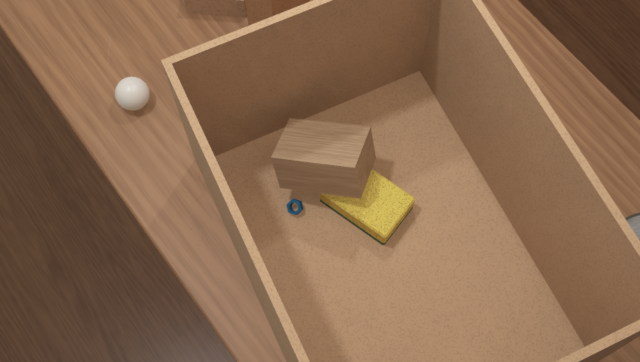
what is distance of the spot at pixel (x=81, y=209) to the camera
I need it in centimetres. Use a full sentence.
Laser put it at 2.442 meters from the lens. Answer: The spot at pixel (x=81, y=209) is at a depth of 244.2 cm.
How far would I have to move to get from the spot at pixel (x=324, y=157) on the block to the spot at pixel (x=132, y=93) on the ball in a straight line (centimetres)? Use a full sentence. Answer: Measured in 3D, the distance from the spot at pixel (x=324, y=157) on the block to the spot at pixel (x=132, y=93) on the ball is 33.7 cm.
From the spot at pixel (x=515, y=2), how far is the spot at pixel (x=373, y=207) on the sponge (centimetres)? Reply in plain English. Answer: Straight-line distance, the spot at pixel (x=373, y=207) on the sponge to the spot at pixel (x=515, y=2): 46.7 cm.
